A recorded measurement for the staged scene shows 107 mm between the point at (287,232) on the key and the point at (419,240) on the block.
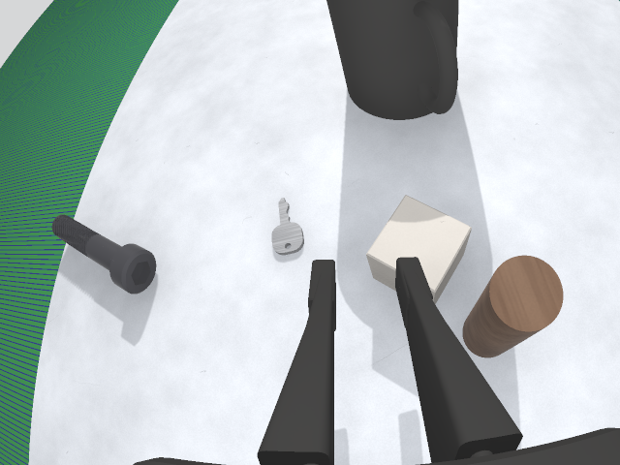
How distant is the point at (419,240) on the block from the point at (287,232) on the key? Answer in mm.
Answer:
107 mm
